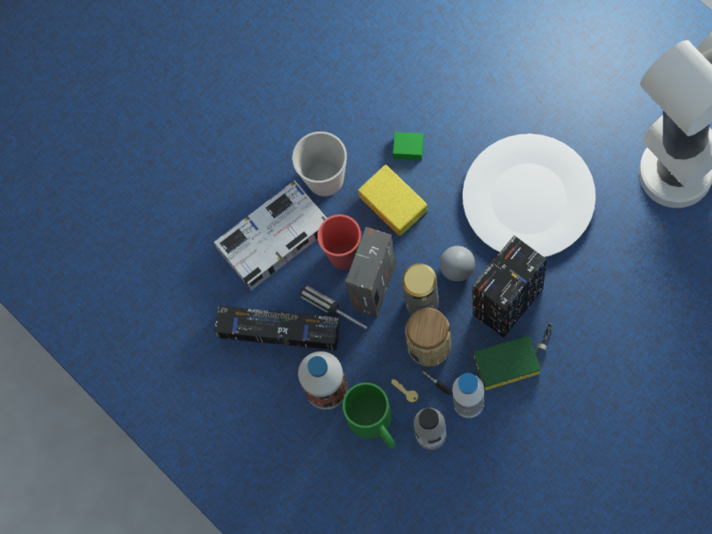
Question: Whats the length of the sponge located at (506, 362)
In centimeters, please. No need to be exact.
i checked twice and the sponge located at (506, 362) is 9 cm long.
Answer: The span of the sponge located at (506, 362) along its longest direction is 9 cm.

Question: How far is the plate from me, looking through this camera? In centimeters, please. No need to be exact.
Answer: The distance from the camera to the plate is 263 cm.

